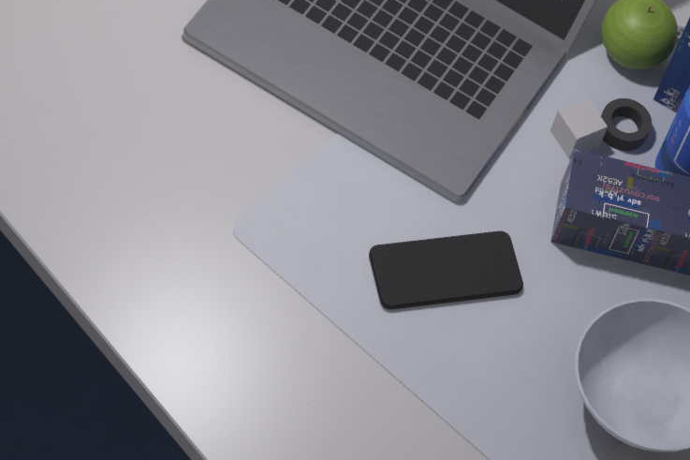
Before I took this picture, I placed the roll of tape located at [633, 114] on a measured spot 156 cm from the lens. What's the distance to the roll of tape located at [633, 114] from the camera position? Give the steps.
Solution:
Depth ≈ 156.0 cm (your figure)
So the depth is 156.0 cm.
